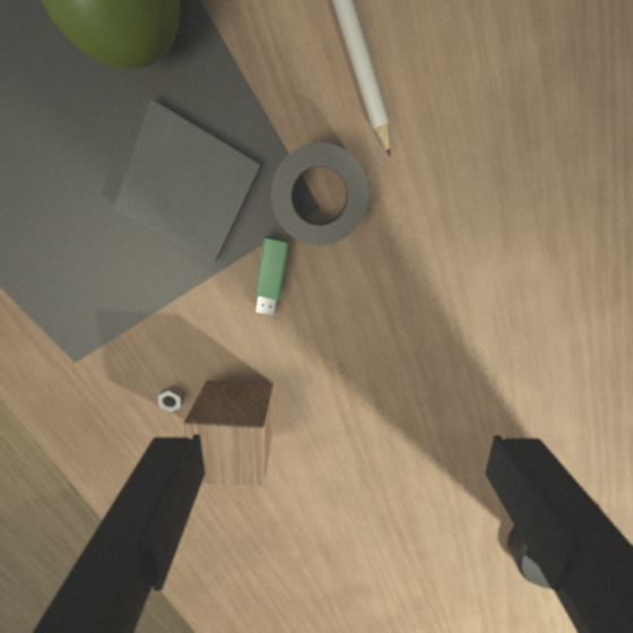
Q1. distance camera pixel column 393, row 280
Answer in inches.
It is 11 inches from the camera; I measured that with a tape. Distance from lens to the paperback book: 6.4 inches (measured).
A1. 11

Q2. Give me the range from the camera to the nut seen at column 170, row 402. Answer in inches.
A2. 12.6

